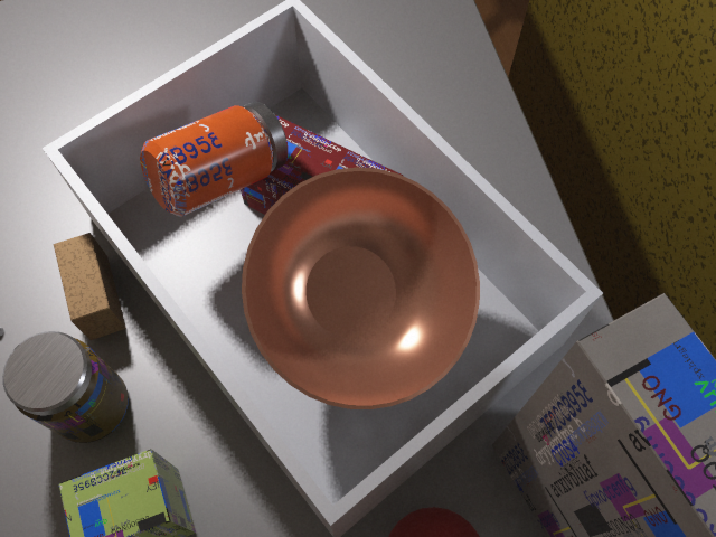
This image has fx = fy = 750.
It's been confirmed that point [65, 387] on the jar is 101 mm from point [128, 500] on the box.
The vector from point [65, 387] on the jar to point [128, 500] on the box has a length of 101 mm.
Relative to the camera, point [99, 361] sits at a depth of 622 mm.
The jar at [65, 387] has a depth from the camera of 584 mm.
